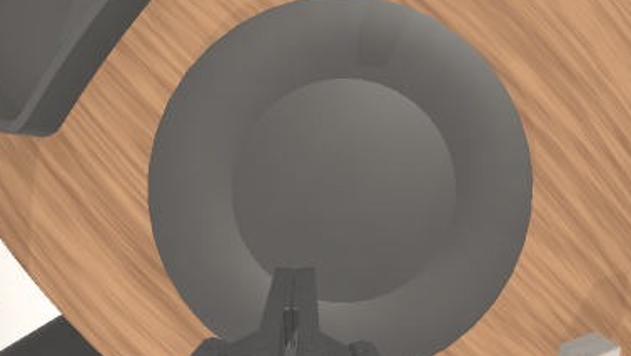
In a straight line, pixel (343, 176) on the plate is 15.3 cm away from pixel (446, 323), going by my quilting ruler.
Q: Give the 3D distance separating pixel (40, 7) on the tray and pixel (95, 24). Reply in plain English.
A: Straight line: 11.6 cm.
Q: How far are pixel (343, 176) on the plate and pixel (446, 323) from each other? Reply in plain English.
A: 15.3 cm, going by the figure you gave.
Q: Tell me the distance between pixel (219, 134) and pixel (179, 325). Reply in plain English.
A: 17.2 cm
